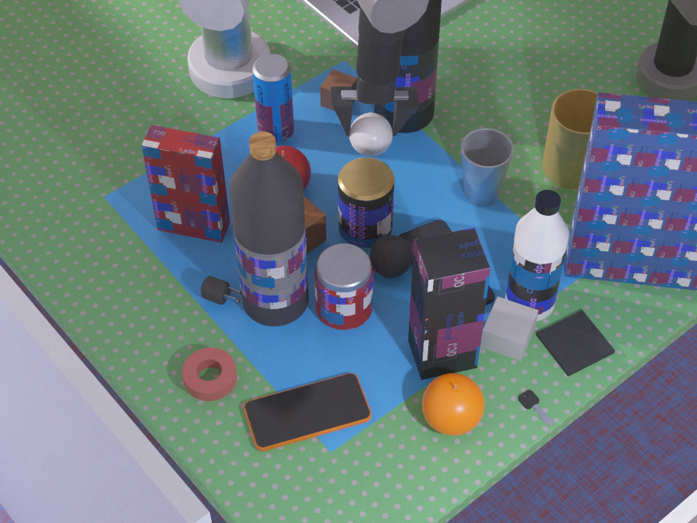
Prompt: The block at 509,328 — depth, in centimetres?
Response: 171 centimeters

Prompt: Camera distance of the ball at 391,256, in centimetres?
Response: 176 centimeters

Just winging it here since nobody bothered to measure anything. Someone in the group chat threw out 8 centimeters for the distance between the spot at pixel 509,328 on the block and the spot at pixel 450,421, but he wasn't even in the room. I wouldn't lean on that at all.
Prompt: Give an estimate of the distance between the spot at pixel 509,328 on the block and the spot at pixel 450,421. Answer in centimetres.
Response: 16 centimeters

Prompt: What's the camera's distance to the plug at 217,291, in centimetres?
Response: 175 centimeters

